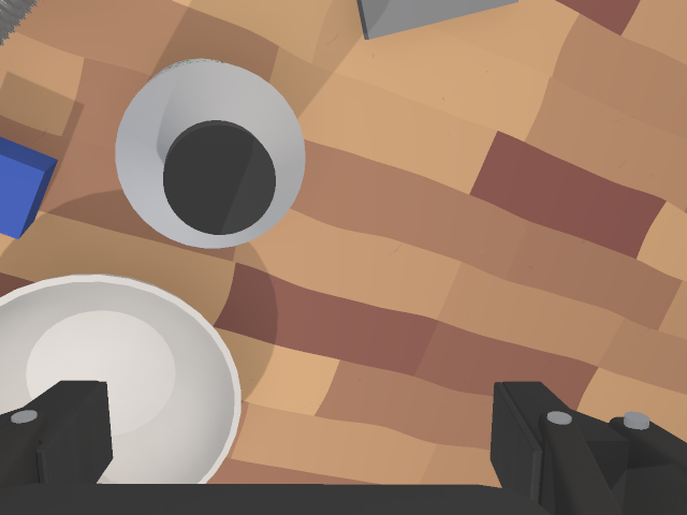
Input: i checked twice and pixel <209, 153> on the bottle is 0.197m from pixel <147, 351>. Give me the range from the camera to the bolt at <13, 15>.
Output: about 0.274m
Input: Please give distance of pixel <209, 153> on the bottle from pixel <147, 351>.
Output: 0.197m
